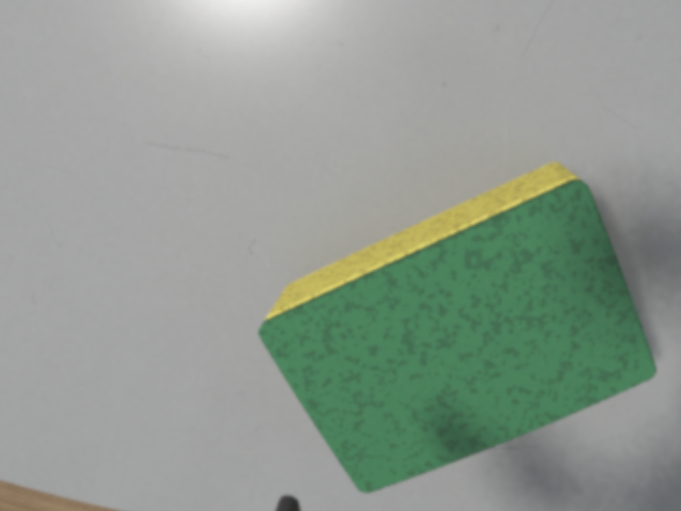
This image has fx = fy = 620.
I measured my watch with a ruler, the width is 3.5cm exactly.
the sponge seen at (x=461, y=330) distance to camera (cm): 16.6
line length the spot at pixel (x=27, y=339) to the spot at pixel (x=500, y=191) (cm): 19.3
